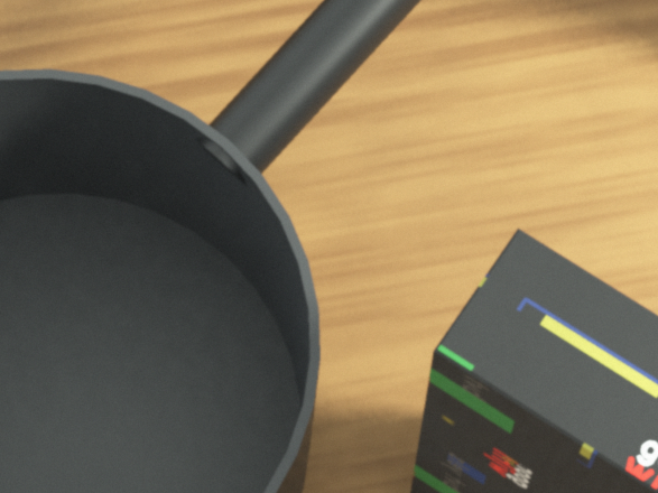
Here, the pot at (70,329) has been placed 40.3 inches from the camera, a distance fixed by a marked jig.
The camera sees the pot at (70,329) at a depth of 40.3 inches.
